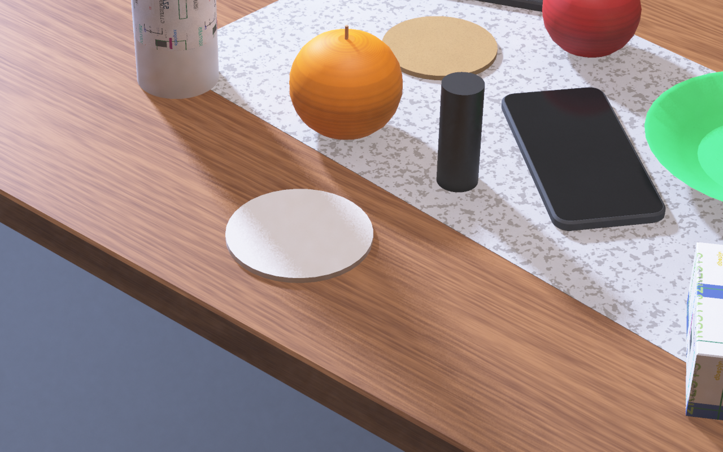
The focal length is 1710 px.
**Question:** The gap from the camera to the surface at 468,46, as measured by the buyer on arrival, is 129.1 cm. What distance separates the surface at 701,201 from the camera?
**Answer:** 114.4 cm

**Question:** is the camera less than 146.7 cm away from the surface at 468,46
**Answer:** yep

